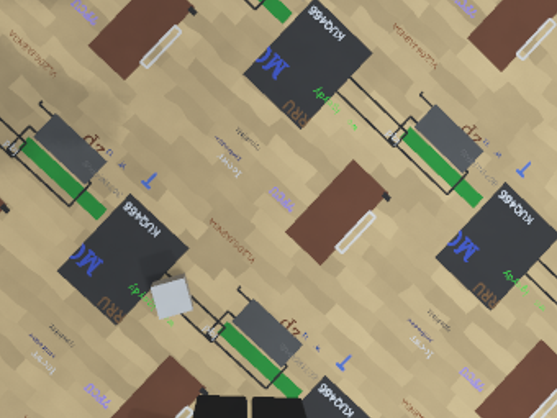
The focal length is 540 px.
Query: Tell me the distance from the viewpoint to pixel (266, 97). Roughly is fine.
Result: approx. 39 cm
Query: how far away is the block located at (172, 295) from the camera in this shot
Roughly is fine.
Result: approx. 37 cm
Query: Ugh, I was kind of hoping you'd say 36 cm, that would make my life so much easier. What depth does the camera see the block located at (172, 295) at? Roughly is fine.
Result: approx. 37 cm
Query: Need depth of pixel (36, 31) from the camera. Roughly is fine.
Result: approx. 36 cm
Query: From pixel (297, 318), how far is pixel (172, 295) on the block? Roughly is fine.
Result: approx. 9 cm
